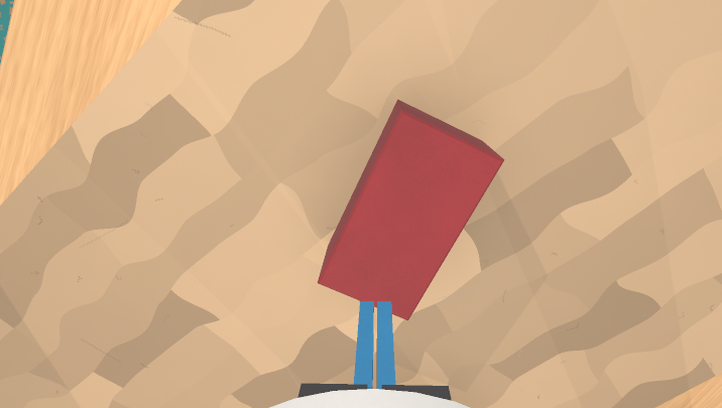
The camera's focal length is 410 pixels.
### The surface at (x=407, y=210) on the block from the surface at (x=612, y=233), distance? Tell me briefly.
~114 mm

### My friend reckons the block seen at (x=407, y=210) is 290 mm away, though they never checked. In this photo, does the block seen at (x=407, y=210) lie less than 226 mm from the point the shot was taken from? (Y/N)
Y

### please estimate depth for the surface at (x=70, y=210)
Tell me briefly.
Estimated at 211 mm.

